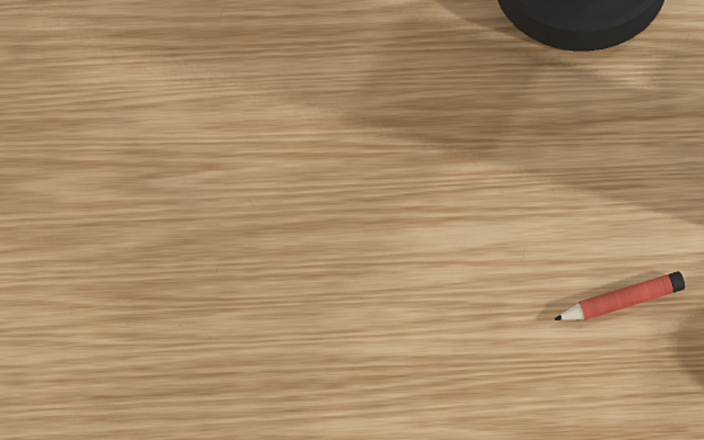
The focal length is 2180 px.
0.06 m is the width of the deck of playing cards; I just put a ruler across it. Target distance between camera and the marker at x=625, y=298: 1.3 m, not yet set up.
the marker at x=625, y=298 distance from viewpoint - 1.51 m.
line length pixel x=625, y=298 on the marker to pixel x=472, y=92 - 0.21 m.
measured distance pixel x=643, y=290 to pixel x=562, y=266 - 0.06 m.
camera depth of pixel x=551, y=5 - 1.61 m.
